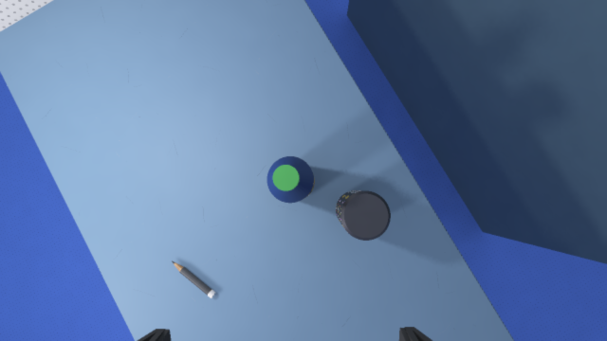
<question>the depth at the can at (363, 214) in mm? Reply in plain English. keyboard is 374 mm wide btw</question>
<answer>The can at (363, 214) is at a depth of 389 mm.</answer>
